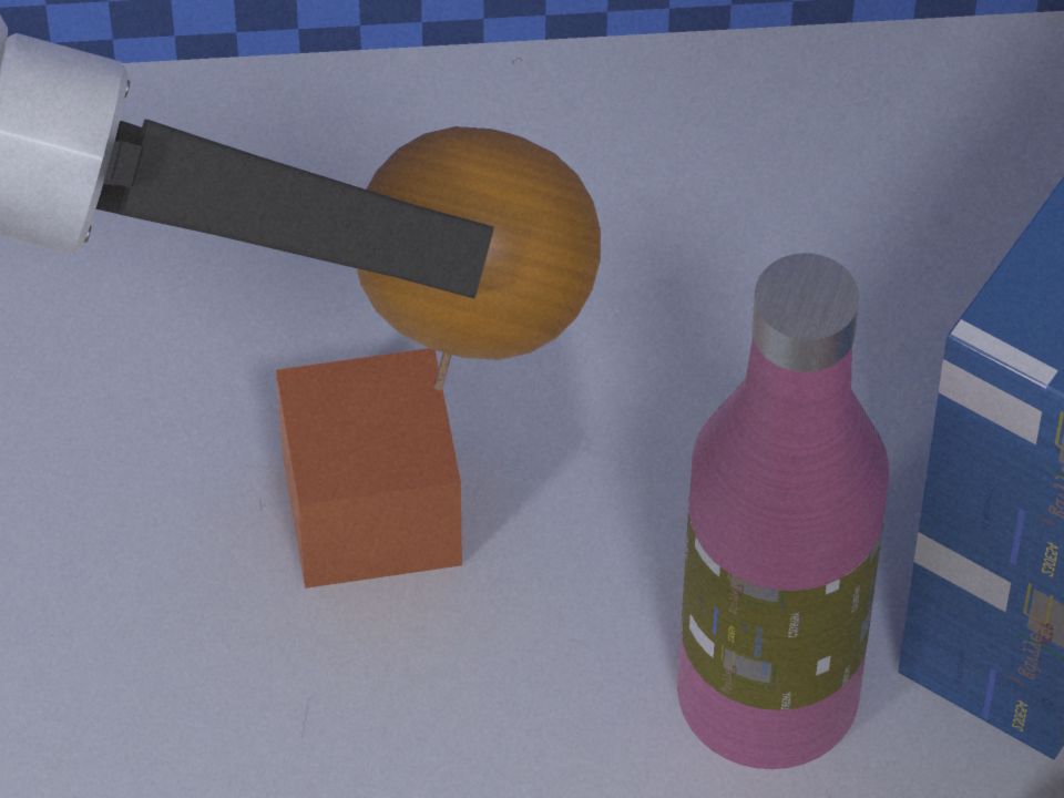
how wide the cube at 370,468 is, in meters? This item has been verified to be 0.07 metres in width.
No need to estimate: it's 0.07 metres.
